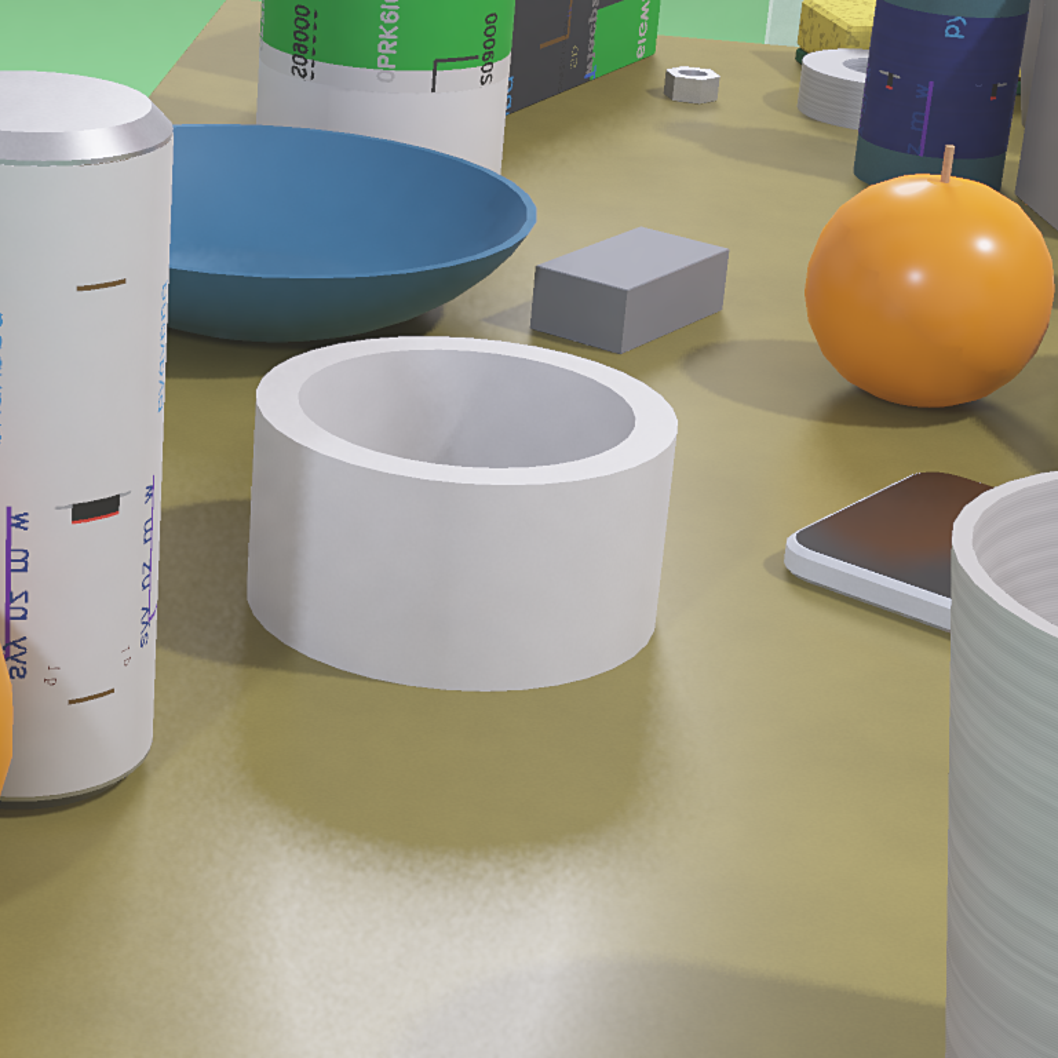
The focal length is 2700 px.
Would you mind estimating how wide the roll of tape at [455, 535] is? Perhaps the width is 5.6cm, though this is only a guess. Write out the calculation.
Depth ≈ 59.7 cm
Edges: (253, 492), (664, 535)
Span in the image = sqrt((664 - 253)^2 + (535 - 492)^2) = 413 px
Physical span = depth * span in the image / focal length = 59.7 * 413 / 2700 = 9.1 cm
